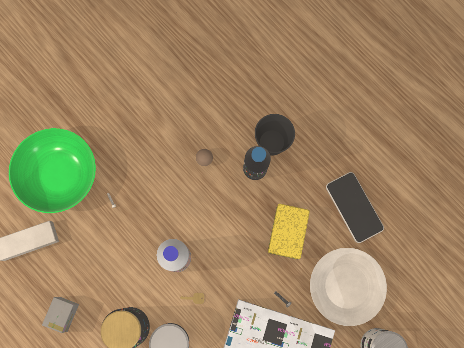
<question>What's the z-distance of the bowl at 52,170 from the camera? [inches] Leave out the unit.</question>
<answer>54.4</answer>
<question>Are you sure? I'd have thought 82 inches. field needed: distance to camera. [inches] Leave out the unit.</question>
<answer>54.4</answer>
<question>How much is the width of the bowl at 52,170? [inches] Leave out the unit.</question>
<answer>7.4</answer>
